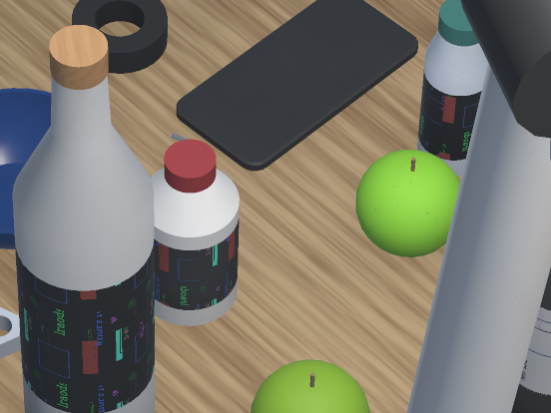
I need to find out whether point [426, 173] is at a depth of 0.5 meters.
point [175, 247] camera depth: 1.9 meters
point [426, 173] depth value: 1.9 meters
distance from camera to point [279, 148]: 2 meters
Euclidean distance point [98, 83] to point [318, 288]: 0.3 meters
